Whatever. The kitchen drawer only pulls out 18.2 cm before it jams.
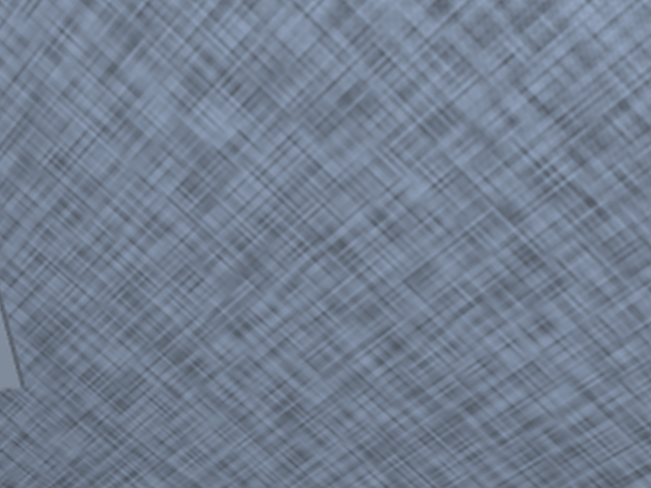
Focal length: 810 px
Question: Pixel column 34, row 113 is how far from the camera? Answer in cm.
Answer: 19.4

